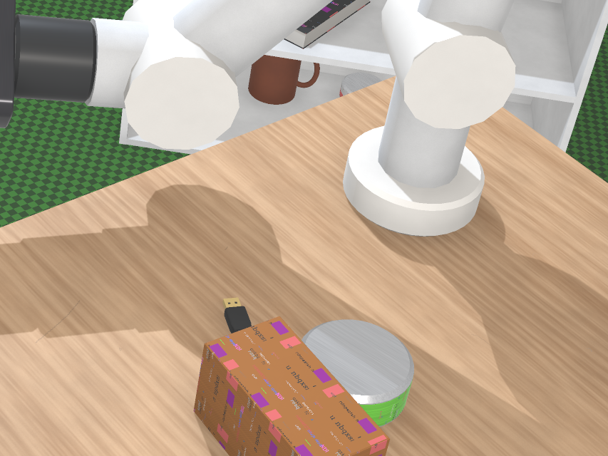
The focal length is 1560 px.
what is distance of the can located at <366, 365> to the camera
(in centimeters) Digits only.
111.4
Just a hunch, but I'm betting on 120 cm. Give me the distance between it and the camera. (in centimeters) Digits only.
111.4
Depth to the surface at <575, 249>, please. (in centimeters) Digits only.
131.2
